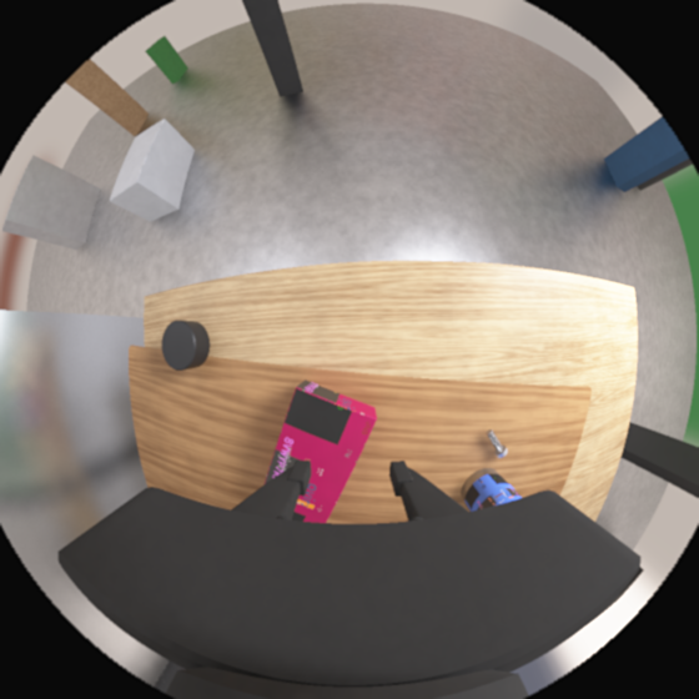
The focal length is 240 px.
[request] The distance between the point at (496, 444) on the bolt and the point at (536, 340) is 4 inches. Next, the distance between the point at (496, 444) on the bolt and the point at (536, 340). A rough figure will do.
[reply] 4 inches
